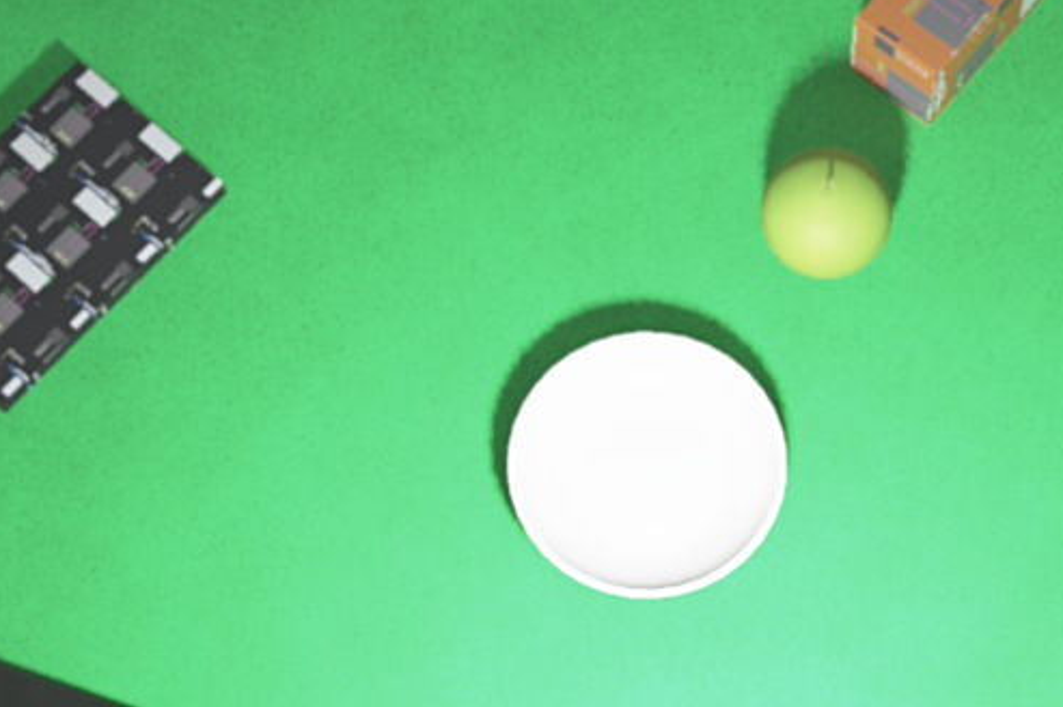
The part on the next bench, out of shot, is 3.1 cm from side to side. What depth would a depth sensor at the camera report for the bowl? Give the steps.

Physical size ≈ 16.4 cm
Edges: (509, 465), (783, 465)
Size in the image = 783 - 509 = 274 px
Focal length ≈ 2770 px
Distance from the camera = focal length · physical size / size in the image = 2770 · 16.4 / 274 = 165.8 cm
